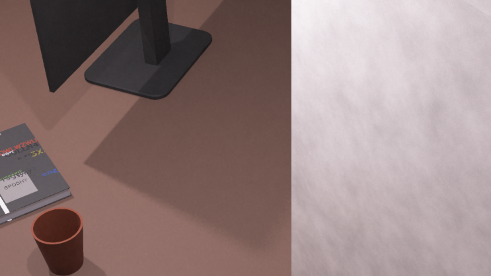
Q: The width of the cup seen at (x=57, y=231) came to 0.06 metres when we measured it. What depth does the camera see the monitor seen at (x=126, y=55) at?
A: 1.59 metres
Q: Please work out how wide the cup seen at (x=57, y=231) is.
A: 0.06 metres
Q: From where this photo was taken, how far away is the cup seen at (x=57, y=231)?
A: 1.24 metres
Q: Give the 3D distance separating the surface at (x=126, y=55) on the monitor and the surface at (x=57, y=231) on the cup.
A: 0.45 metres
